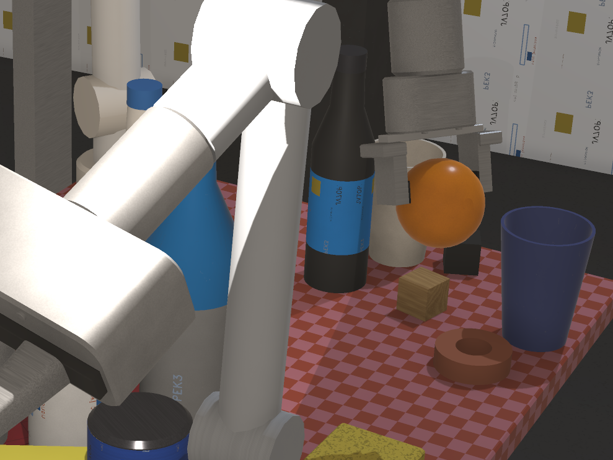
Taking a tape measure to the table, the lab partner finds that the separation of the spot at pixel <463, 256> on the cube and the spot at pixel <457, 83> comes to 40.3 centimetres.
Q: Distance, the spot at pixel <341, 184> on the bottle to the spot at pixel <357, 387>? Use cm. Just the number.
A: 20.7
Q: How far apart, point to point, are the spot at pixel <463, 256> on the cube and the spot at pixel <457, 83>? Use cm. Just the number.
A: 40.3
